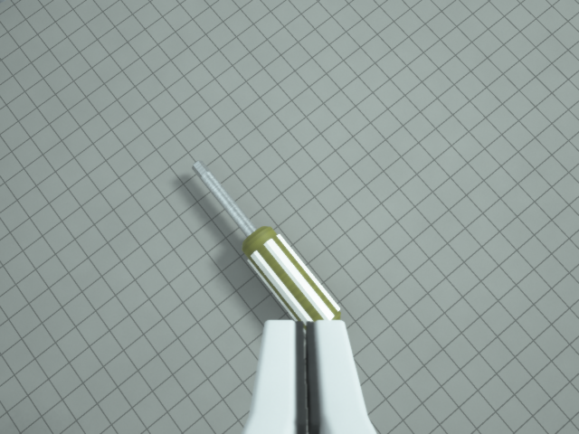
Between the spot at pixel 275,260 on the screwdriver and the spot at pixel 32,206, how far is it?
169 millimetres.
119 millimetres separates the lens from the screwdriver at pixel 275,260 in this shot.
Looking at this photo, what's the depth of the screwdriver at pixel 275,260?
119 millimetres.
